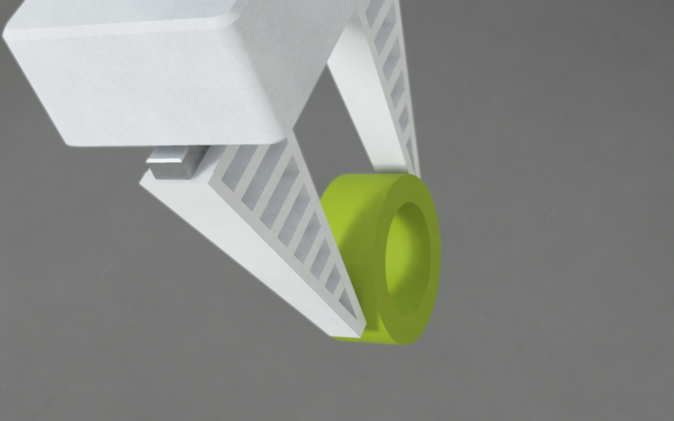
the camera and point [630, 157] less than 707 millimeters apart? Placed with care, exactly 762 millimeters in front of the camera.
no
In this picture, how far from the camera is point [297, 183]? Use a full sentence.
Point [297, 183] sits 353 millimeters from the camera.
